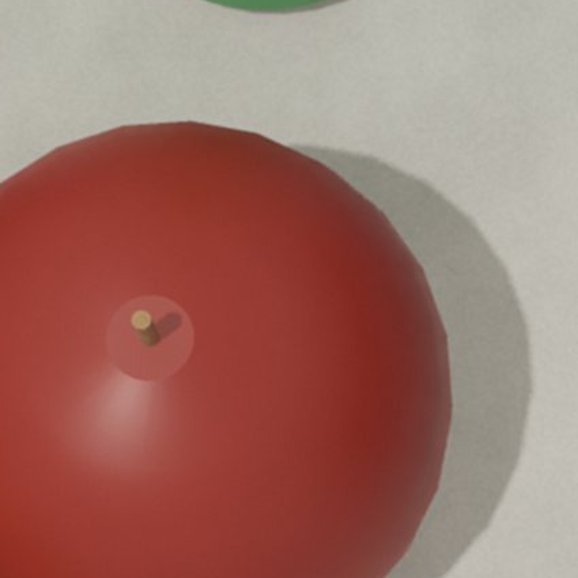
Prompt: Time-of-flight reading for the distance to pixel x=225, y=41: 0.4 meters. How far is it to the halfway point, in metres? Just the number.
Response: 0.2

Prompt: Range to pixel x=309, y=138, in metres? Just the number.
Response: 0.39

